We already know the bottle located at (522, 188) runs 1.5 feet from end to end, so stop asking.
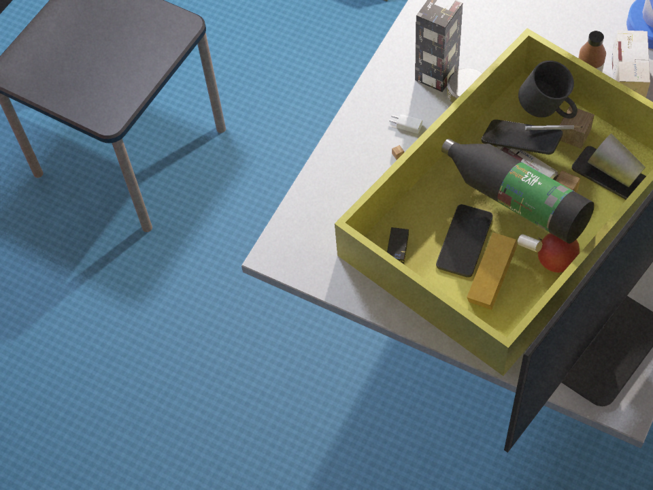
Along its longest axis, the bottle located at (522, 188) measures 1.5 feet.
